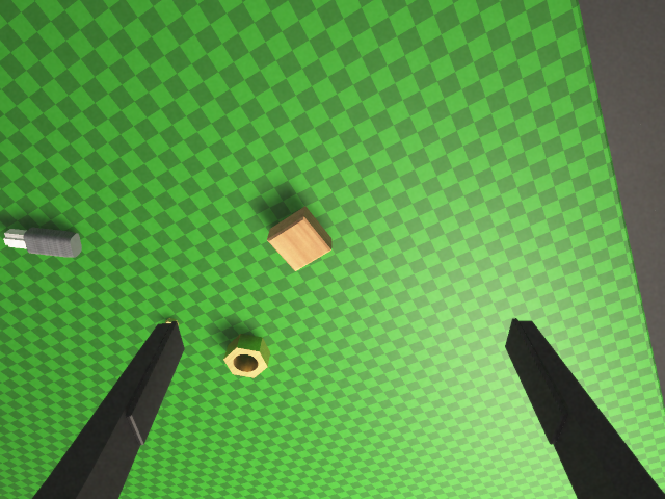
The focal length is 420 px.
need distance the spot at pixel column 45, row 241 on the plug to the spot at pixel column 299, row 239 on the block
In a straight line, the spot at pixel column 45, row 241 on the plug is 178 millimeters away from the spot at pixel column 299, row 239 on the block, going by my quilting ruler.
Measured point to point, the spot at pixel column 45, row 241 on the plug and the spot at pixel column 299, row 239 on the block are 178 millimeters apart.
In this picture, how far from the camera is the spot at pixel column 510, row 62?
Along the camera's viewing axis, the spot at pixel column 510, row 62 is 240 millimeters out.
